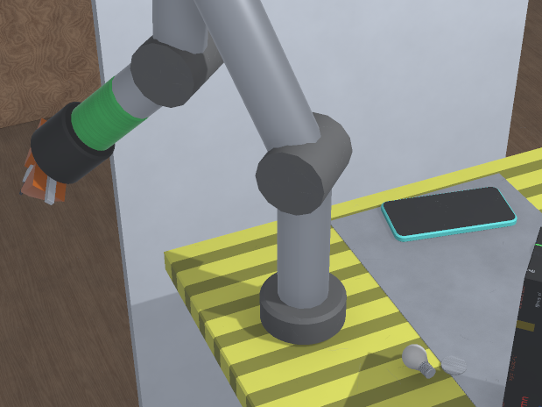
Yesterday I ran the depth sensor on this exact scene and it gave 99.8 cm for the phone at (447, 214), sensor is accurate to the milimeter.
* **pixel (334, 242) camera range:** 97.9 cm
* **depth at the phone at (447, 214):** 99.8 cm
